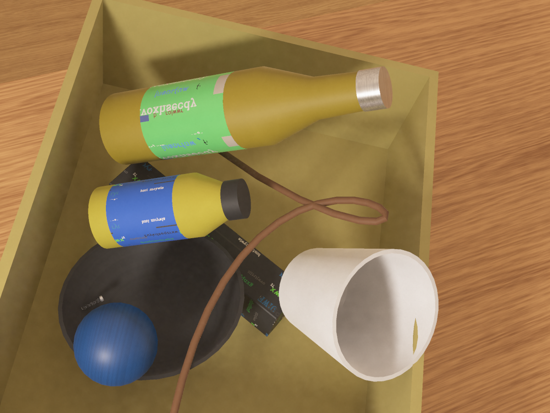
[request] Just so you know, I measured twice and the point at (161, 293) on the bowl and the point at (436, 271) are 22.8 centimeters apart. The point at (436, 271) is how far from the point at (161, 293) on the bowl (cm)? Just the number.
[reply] 22.8
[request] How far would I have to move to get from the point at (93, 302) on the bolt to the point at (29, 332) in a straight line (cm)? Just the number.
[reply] 5.7
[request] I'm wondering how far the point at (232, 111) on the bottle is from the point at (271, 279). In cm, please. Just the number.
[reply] 13
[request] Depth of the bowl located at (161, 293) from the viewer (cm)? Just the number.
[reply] 56.9
